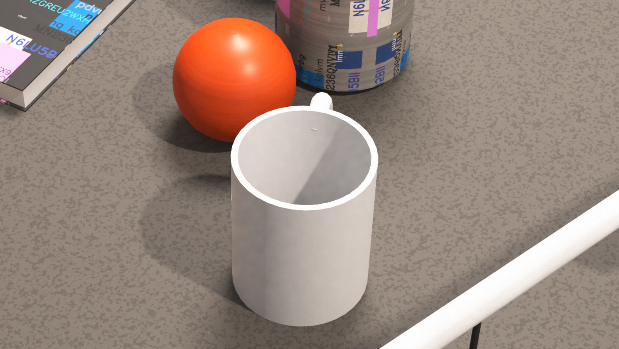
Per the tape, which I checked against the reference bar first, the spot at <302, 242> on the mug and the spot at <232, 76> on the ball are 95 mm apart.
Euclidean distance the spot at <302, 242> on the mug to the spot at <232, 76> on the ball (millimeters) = 95
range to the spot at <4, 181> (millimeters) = 618
